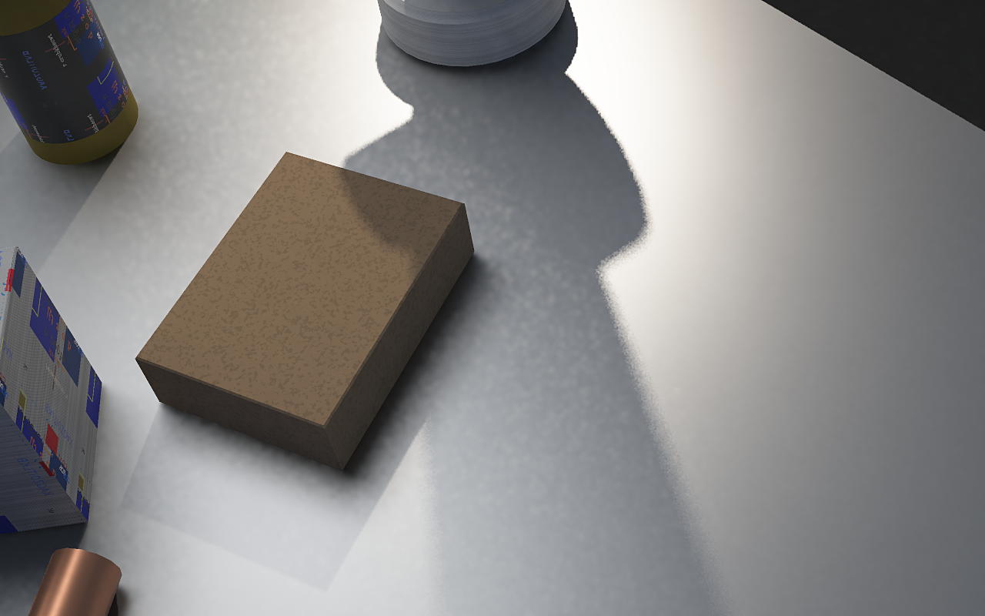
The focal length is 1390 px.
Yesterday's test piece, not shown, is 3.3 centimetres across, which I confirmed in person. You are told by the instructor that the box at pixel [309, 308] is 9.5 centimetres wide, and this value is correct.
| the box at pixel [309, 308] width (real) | 9.5 centimetres |
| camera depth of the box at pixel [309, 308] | 56 centimetres |
